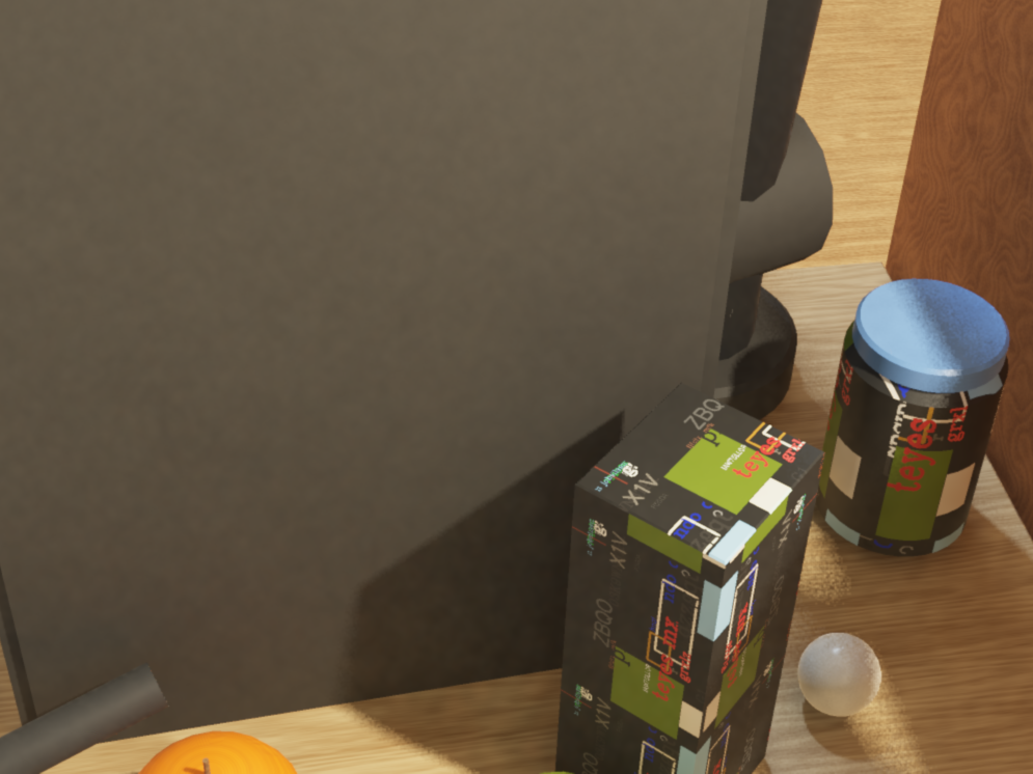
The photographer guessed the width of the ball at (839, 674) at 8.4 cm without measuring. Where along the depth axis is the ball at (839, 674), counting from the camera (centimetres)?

79.1 cm

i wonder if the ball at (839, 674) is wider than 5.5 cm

no

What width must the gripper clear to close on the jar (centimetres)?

8.1 cm

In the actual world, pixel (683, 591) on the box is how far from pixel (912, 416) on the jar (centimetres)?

23.5 cm

